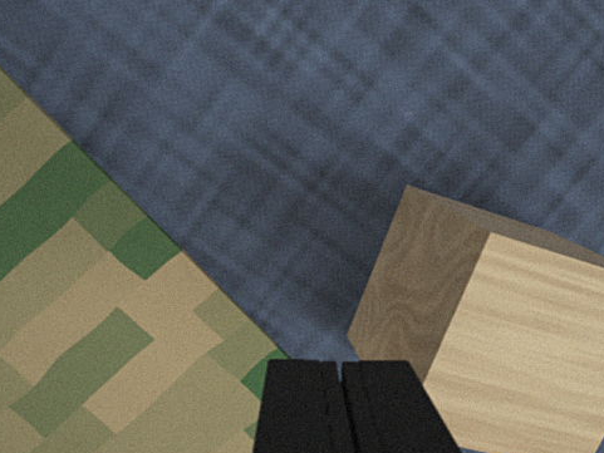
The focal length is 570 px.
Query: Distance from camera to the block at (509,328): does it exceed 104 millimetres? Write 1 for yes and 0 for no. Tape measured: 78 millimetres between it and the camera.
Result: 0
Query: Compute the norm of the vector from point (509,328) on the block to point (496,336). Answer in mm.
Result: About 2 millimetres
